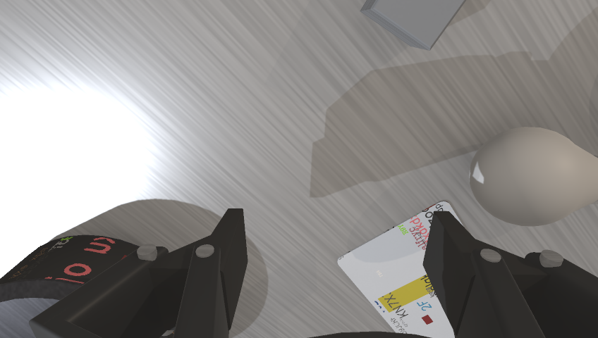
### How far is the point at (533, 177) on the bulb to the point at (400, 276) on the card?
about 2.9 inches

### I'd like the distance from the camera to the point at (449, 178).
about 5.2 inches

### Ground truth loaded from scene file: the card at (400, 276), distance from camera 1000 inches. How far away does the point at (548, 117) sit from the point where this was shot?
about 4.7 inches

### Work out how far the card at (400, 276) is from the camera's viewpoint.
Roughly 5.9 inches. The 1000 inches figure must have the wrong number or unit.

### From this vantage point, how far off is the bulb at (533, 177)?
about 3.8 inches

